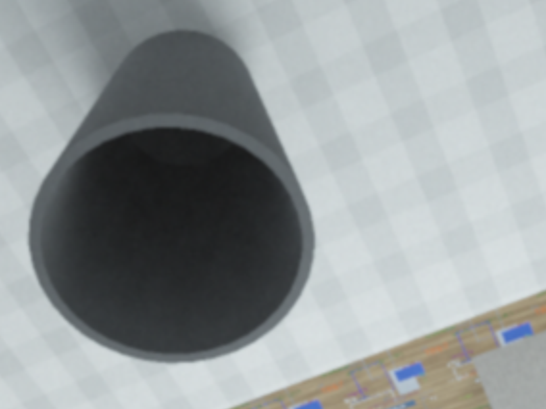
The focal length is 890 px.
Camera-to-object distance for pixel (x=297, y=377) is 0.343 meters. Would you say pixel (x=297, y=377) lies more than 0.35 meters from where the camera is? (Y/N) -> N
